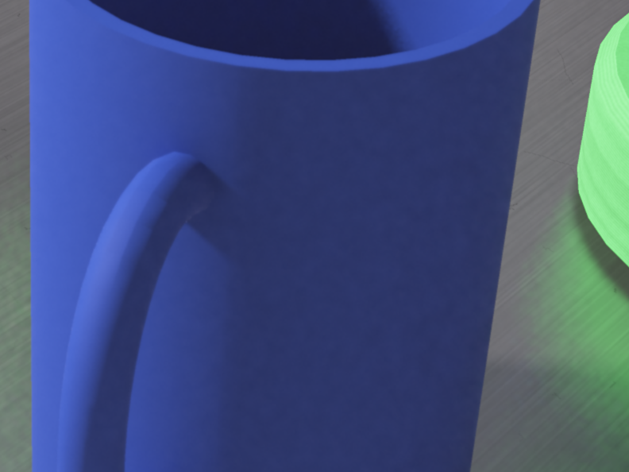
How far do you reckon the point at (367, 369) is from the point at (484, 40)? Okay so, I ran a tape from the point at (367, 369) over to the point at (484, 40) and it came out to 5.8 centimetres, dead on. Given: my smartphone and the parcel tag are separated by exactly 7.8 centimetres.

5.8 centimetres

